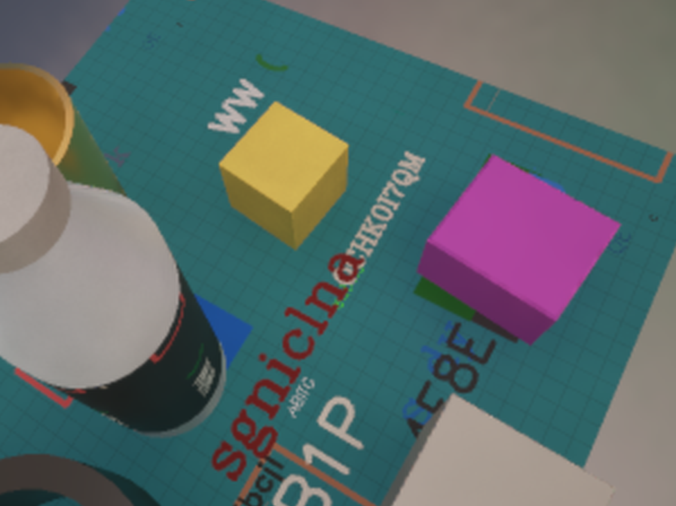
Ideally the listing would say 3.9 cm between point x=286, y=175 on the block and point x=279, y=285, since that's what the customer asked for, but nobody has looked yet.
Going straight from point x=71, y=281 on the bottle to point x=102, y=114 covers 21.9 cm.
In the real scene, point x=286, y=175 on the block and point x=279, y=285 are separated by 5.4 cm, point to point.
